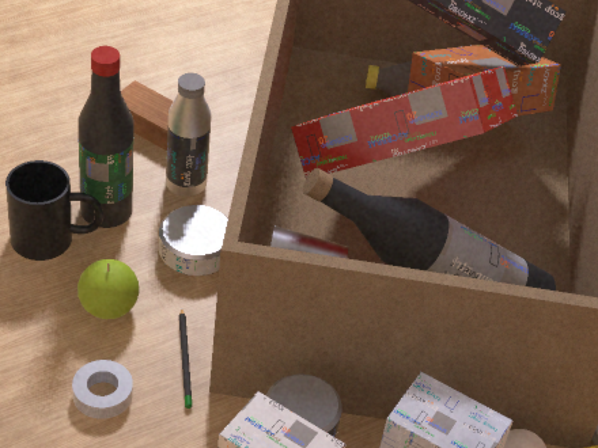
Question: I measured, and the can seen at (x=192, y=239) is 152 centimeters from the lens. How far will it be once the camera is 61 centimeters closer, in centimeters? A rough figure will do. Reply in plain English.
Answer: That comes to 91 centimeters.

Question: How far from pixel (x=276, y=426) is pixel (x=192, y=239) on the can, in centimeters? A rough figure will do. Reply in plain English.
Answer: It comes to 36 centimeters.

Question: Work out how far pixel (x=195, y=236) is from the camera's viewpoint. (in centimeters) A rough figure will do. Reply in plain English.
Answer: 152 centimeters from the camera.

